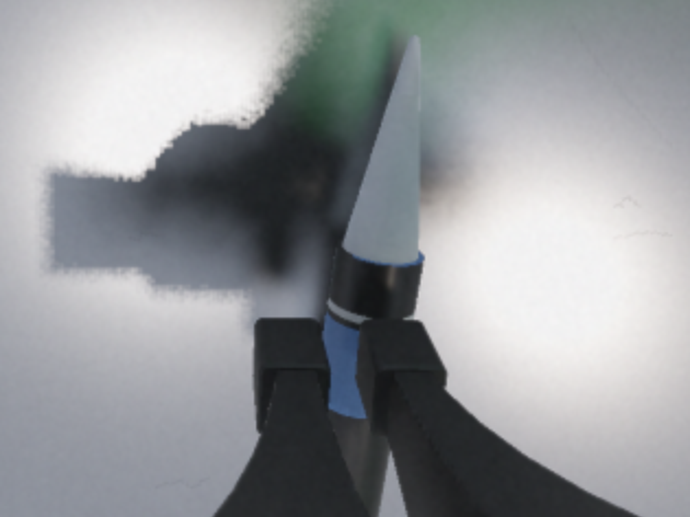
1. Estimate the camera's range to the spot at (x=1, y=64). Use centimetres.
The spot at (x=1, y=64) has a depth from the camera of 13.5cm.
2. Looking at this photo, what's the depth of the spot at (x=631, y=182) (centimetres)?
In camera coordinates, the spot at (x=631, y=182) has a depth of 15.5cm.
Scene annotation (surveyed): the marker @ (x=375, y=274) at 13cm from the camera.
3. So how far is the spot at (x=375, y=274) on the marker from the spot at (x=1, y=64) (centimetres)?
The vector from the spot at (x=375, y=274) on the marker to the spot at (x=1, y=64) has a length of 6.9cm.
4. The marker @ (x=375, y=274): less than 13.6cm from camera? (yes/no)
Yes
